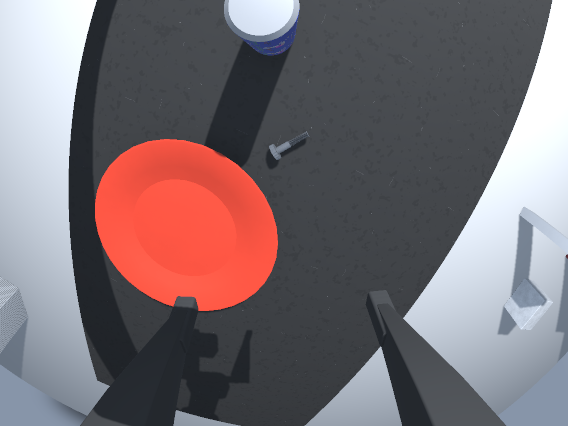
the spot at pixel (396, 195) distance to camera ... 37 cm
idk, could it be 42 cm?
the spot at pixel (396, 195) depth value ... 37 cm
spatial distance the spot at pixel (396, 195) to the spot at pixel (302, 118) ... 16 cm
